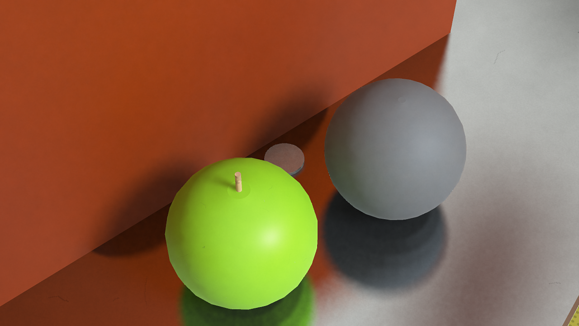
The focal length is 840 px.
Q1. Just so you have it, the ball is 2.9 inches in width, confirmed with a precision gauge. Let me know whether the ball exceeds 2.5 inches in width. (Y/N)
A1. Y

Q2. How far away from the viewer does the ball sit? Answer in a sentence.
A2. It's 16.5 inches away.

